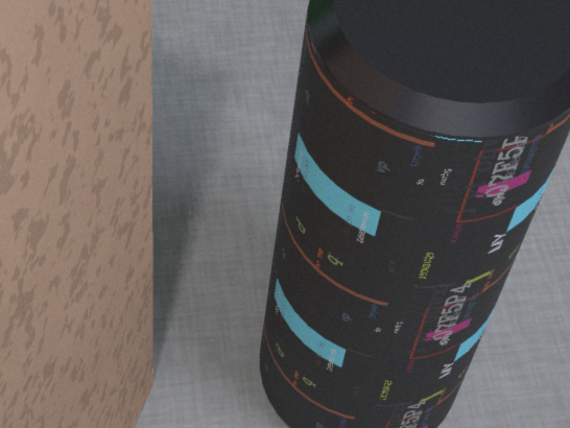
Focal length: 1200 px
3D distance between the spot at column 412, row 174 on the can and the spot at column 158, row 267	139 millimetres
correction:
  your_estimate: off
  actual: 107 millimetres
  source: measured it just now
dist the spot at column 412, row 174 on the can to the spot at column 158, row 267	107 millimetres
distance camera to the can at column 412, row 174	161 millimetres
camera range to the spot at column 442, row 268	179 millimetres
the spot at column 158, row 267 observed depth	257 millimetres
